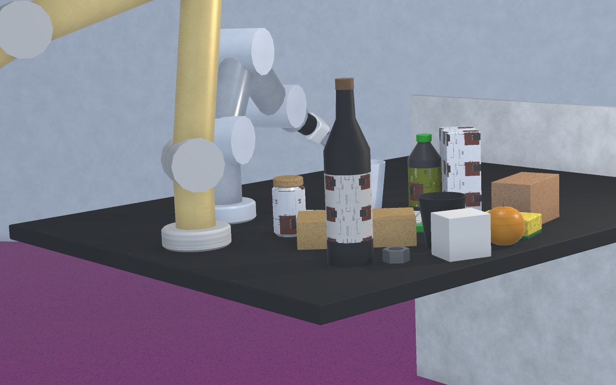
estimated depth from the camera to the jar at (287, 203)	2.2 m
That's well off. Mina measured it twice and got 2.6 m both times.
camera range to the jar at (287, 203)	2.6 m
